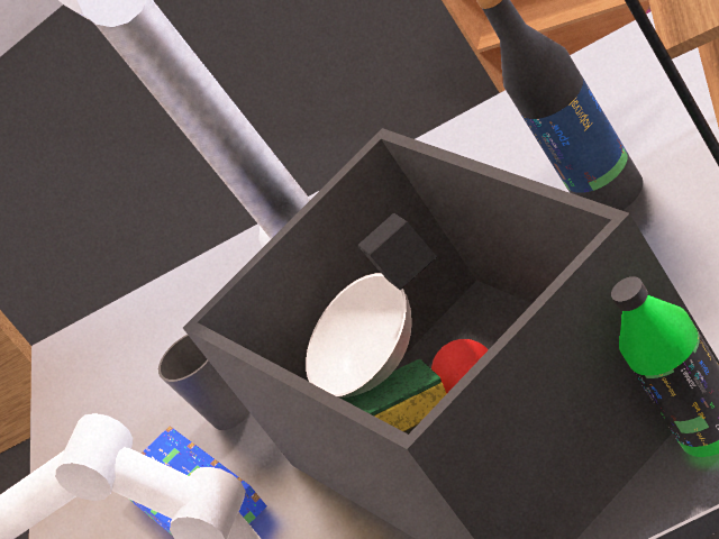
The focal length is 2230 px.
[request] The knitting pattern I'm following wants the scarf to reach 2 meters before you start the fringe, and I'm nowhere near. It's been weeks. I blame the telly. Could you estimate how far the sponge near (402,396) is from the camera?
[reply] approximately 2.21 meters
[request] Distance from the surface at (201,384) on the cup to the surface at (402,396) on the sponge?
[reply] approximately 0.3 meters
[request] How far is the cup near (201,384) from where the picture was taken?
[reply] approximately 2.43 meters
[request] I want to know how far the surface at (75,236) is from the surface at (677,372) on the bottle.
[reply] approximately 2.48 meters
